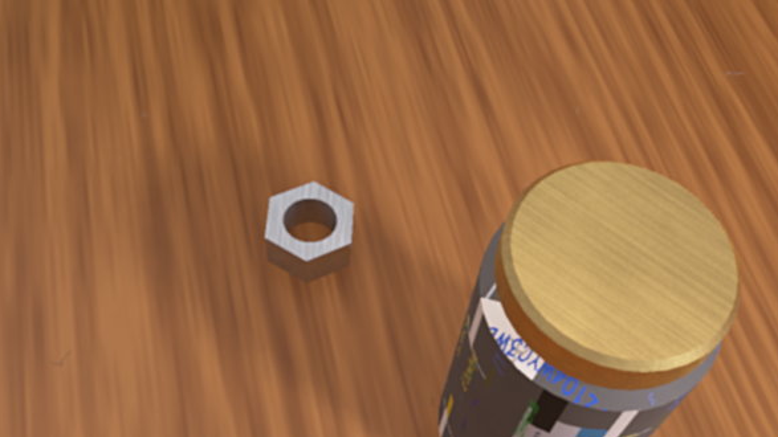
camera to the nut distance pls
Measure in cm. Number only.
34.8
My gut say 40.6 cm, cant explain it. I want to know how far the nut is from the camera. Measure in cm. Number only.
34.8
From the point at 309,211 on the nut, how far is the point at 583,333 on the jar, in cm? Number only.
17.3
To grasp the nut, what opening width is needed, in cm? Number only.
3.1
